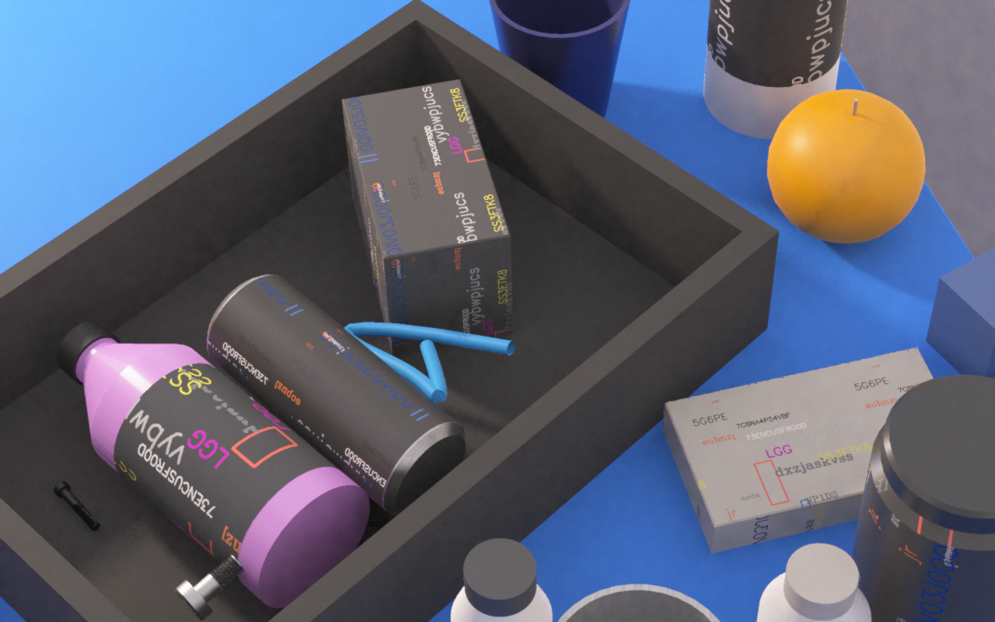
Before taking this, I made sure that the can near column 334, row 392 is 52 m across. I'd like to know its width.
52 m can't be right. It looks like about 52 mm.
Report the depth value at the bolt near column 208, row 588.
901 mm
